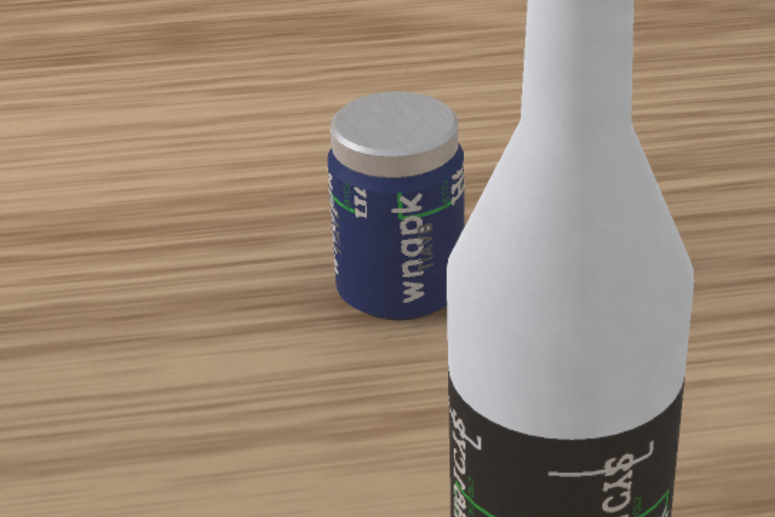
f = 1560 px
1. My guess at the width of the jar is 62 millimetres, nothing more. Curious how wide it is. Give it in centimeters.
6.3
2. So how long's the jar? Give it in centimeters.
11
